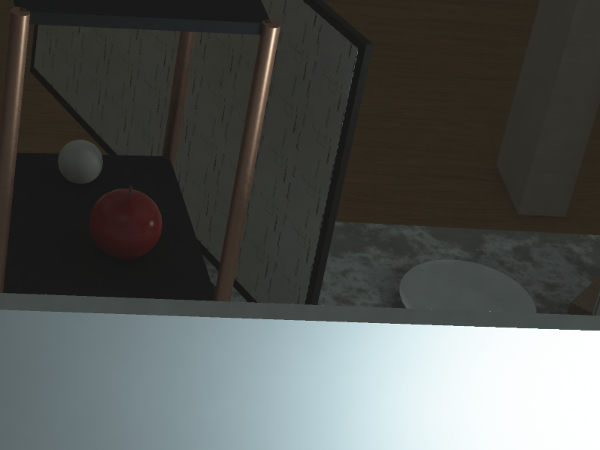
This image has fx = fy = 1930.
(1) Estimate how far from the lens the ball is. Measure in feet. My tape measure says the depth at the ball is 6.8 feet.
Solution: The ball sits 6.8 feet from the camera.
